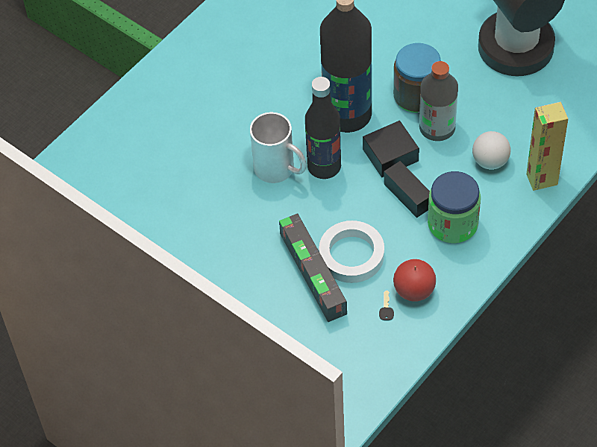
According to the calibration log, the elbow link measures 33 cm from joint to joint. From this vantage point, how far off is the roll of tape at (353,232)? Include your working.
True size ~ 10.7 cm
Endpoints: (327, 265), (380, 235)
Apparent size = sqrt((380 - 327)**2 + (265 - 235)**2) = 61 px
Focal length ~ 1670 px
Depth = focal length * true size / apparent size = 1670 * 10.7 / 61 = 292.9 cm
